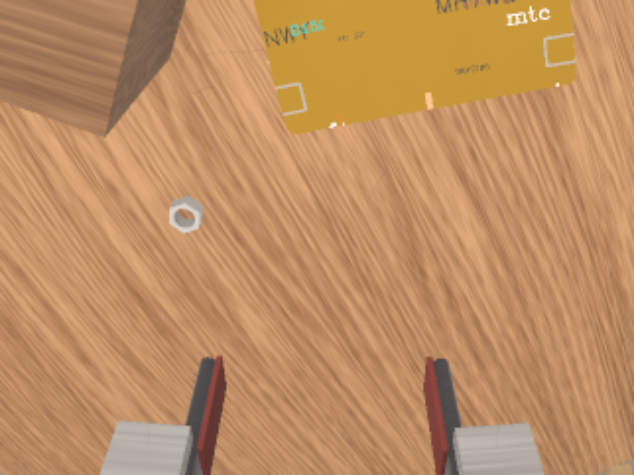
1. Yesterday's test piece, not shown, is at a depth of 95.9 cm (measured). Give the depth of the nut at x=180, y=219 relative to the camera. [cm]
around 20.2 cm
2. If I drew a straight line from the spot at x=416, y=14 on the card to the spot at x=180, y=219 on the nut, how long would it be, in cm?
around 9.6 cm
